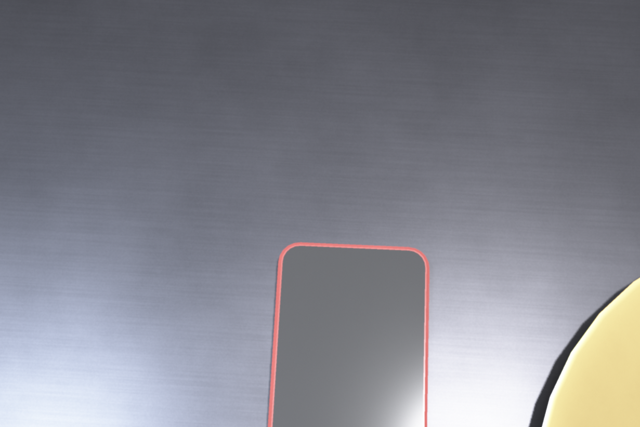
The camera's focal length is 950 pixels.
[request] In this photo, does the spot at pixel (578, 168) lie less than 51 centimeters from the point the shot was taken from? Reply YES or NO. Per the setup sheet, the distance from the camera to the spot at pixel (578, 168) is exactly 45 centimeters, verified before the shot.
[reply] YES
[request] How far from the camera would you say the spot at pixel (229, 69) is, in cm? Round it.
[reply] 47 centimeters
